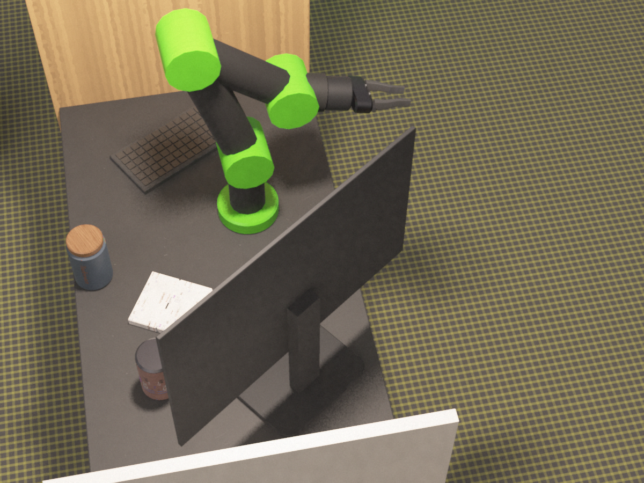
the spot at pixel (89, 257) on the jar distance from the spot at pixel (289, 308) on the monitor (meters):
0.48
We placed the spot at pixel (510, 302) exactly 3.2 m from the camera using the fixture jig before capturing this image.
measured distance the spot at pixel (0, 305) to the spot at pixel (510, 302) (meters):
1.42
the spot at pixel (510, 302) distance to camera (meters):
3.2
